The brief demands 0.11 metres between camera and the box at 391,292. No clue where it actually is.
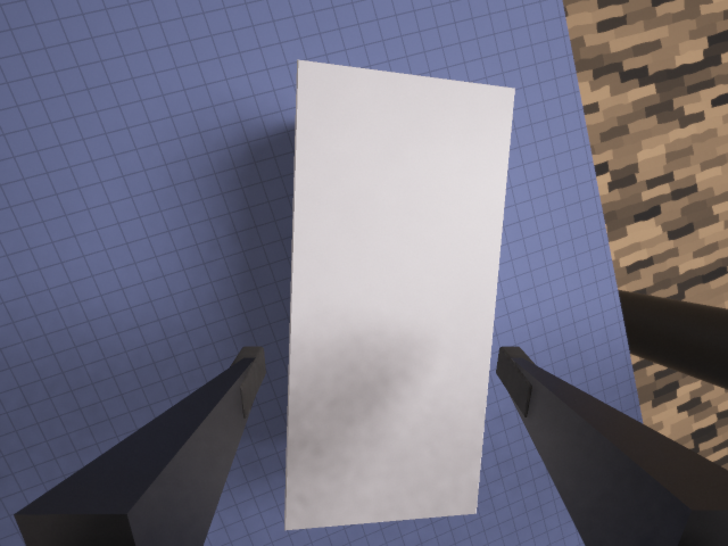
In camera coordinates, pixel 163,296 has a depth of 0.25 metres.
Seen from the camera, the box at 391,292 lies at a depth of 0.19 metres.
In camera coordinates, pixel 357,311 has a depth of 0.18 metres.
